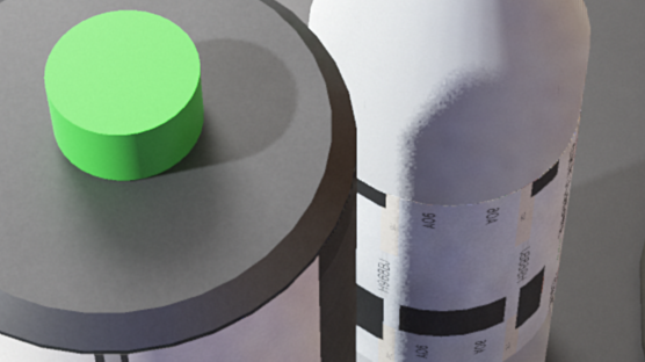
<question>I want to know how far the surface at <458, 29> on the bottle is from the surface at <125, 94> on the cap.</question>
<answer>0.11 m.</answer>
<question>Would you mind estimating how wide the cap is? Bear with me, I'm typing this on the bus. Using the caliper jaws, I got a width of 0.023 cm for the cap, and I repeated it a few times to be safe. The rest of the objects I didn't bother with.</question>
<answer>About 0.023 m, going by the photo. Is 0.023 cm a typo?</answer>
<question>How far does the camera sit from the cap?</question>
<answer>0.314 m.</answer>
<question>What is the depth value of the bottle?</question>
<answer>0.409 m.</answer>
